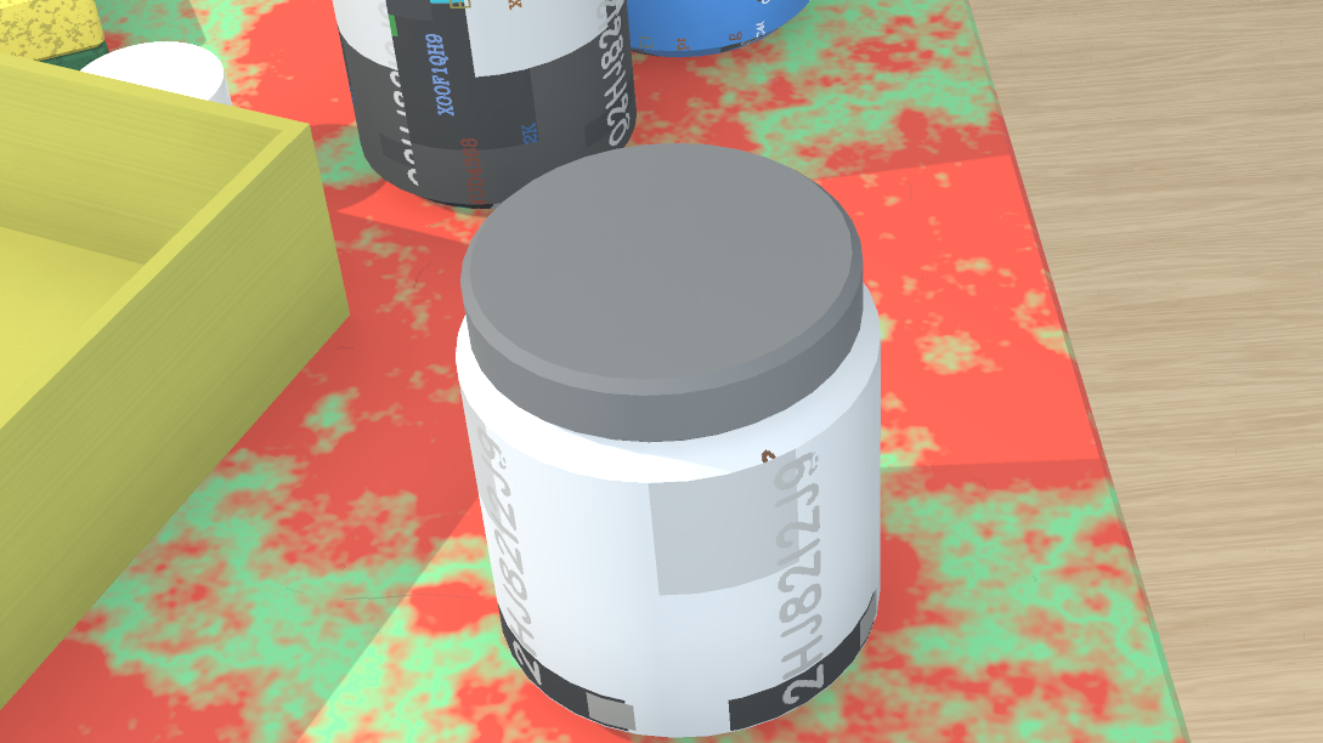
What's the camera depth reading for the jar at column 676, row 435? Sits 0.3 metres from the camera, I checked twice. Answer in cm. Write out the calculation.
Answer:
Depth = 30.0 cm (from the question)
There's nothing to calculate: the depth is 30.0 cm.
